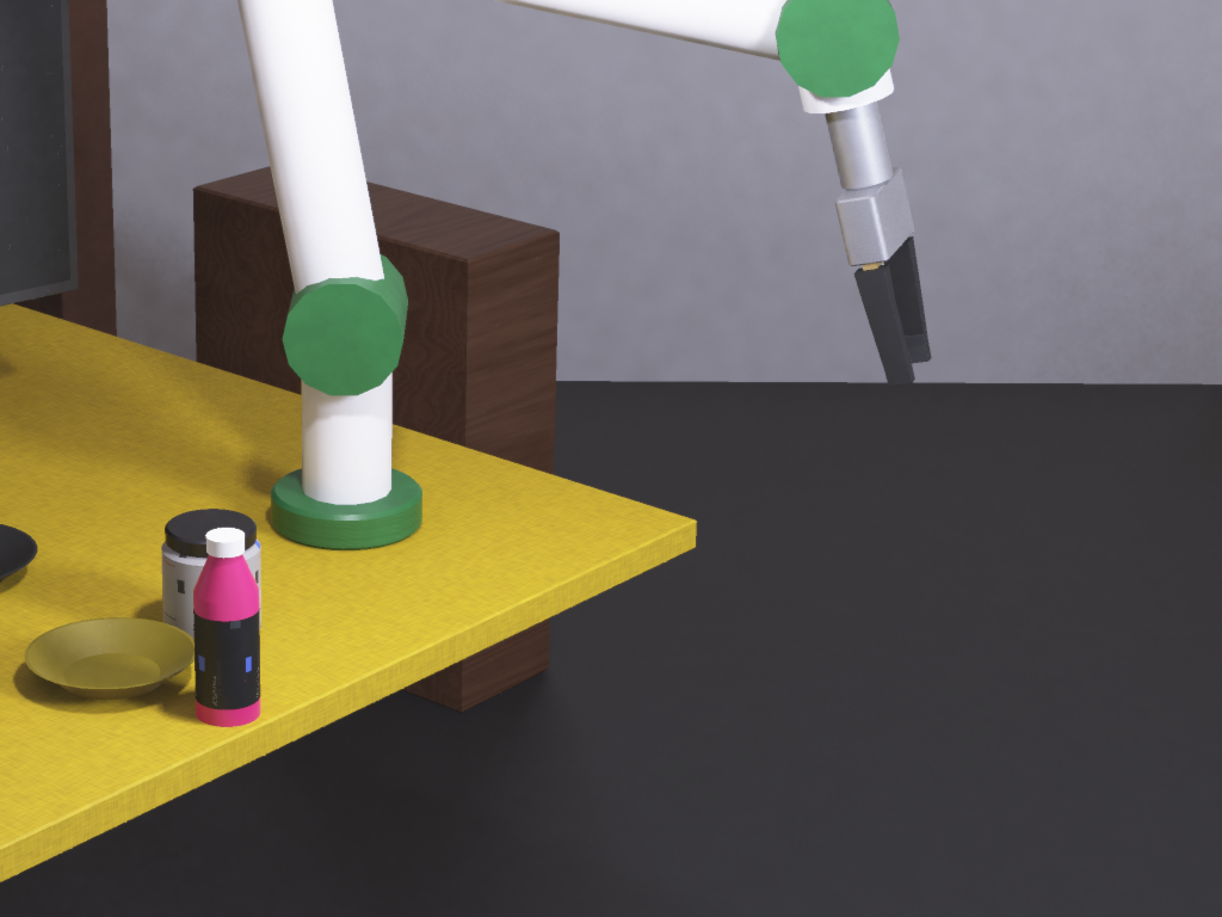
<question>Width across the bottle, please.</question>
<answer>0.05 m</answer>
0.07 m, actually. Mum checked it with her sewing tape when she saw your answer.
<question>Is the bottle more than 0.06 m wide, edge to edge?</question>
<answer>yes</answer>
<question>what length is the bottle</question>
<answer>0.22 m</answer>
